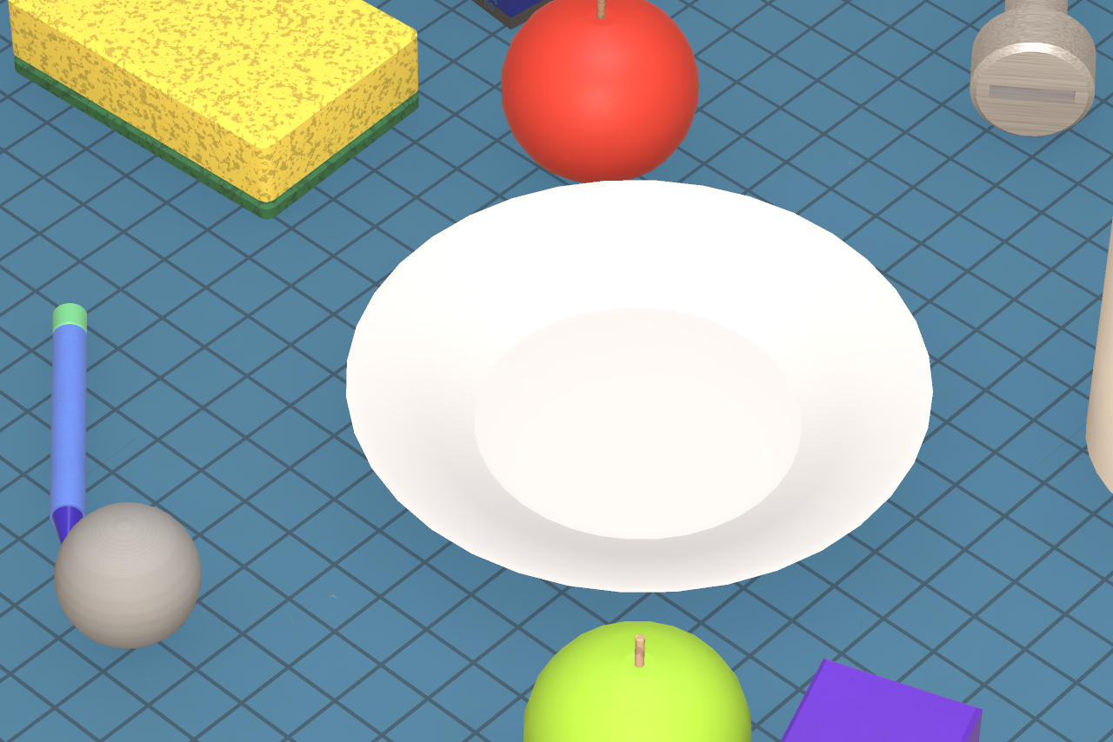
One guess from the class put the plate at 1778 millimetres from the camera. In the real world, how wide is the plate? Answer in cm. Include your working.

Distance from the camera ≈ 124.9 cm
Endpoints: (346, 391), (931, 381)
Span in the image = √((931 − 346)² + (391 − 381)²) = 585 px
Focal length ≈ 4410 px
True span = distance from the camera × span in the image ÷ focal length = 124.9 × 585 ÷ 4410 = 16.6 cm
